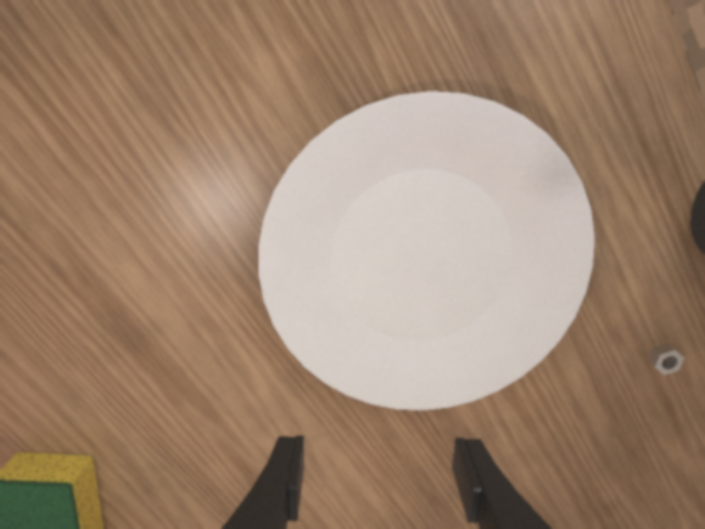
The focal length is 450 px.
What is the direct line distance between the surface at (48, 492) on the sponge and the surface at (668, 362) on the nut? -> 495 millimeters
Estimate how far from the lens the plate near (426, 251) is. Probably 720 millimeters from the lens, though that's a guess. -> 321 millimeters
